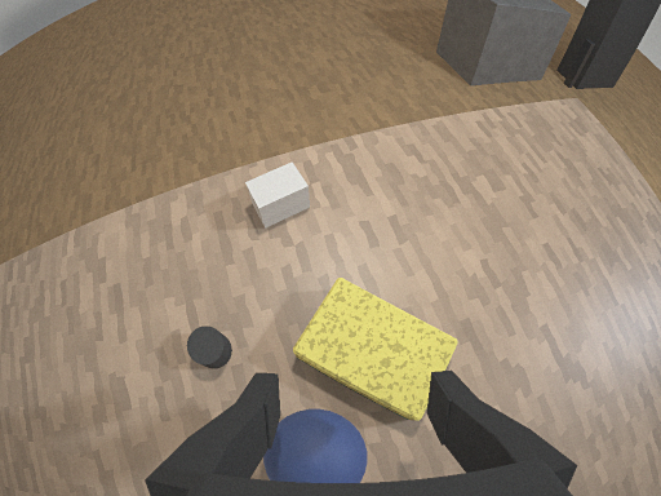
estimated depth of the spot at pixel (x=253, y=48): 67 inches
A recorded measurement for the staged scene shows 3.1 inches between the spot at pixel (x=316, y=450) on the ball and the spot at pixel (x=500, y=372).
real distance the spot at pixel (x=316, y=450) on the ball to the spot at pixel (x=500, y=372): 3.1 inches
